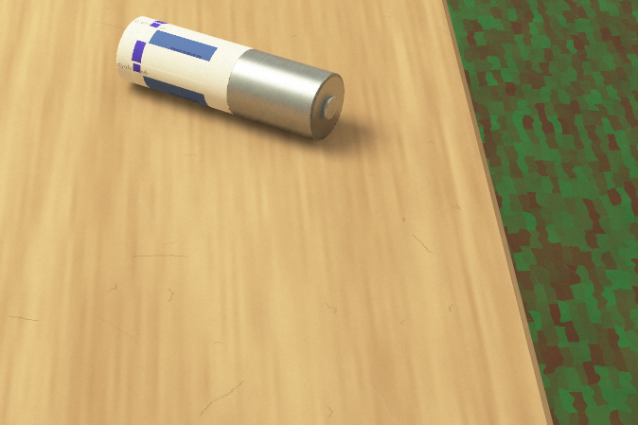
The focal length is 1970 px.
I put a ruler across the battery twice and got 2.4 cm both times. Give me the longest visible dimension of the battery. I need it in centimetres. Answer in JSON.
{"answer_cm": 8.5}
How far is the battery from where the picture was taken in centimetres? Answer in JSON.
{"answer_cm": 68.8}
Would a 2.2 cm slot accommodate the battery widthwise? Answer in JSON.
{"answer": false}
